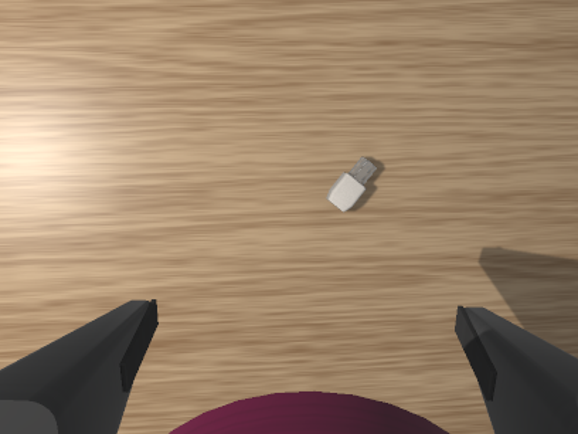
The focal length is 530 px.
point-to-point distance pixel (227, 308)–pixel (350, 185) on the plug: 11.6 cm
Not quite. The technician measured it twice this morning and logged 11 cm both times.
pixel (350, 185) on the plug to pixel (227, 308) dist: 11 cm
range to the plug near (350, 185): 32.4 cm
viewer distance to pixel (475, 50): 33.5 cm
